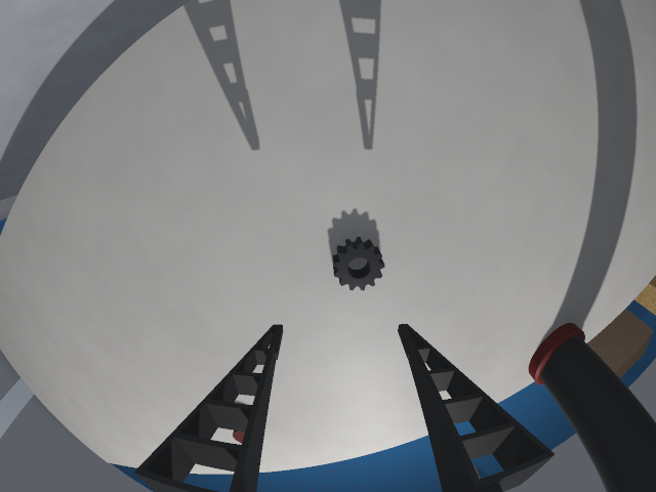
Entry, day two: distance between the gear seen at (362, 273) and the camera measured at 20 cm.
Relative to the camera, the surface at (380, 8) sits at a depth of 14 cm.
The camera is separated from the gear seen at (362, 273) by 20 cm.
